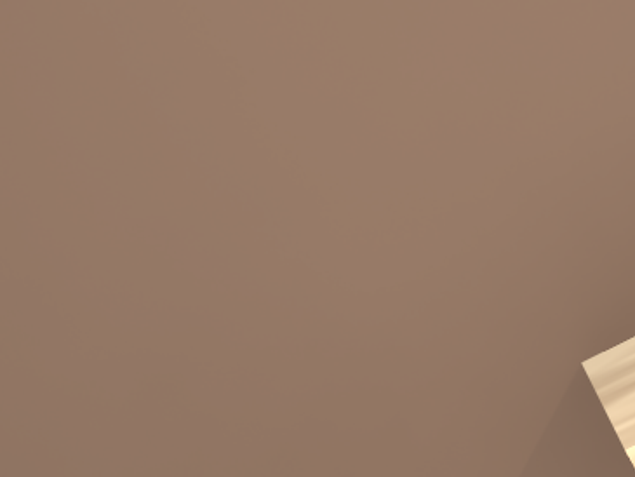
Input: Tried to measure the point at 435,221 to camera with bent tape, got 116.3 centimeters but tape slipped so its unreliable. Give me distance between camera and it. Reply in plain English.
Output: 15.4 centimeters.
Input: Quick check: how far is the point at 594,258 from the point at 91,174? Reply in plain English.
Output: Close to 8.6 centimeters.
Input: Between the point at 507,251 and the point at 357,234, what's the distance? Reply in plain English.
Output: It's about 2.5 centimeters.
